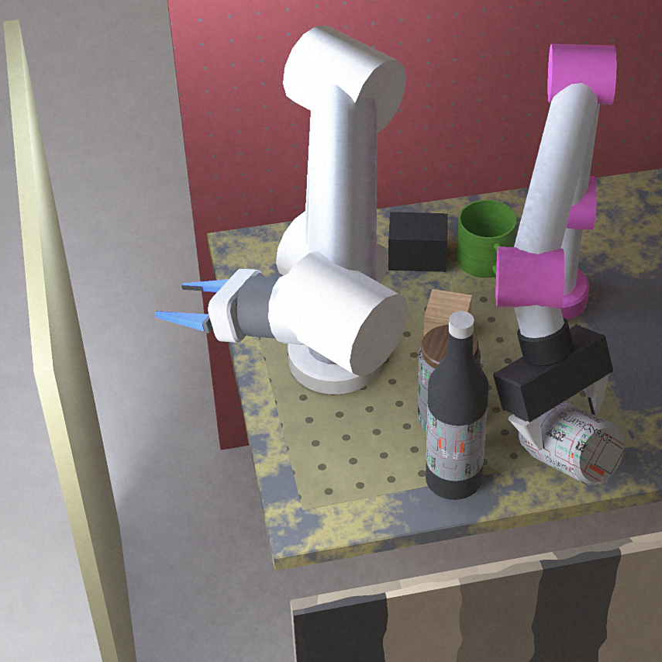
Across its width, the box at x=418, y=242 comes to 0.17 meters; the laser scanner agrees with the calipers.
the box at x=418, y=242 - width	0.17 meters
